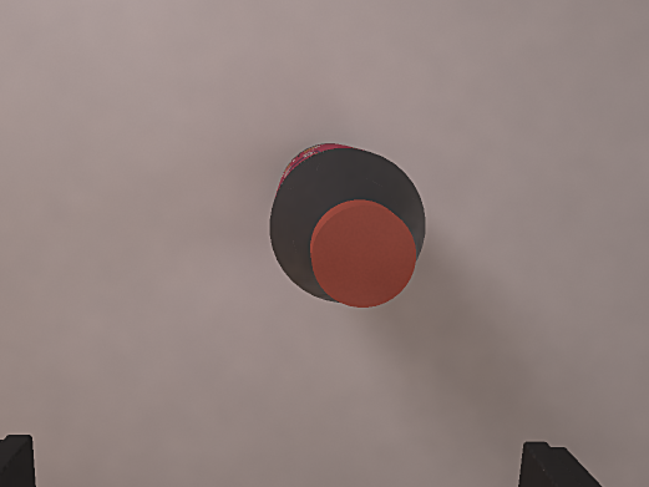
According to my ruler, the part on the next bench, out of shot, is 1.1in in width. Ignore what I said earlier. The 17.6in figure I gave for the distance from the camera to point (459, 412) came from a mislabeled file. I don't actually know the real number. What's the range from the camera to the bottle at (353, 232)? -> 6.1in
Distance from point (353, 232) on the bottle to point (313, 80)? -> 6.8in
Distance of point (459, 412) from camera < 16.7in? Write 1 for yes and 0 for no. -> 1
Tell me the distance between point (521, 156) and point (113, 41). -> 9.4in
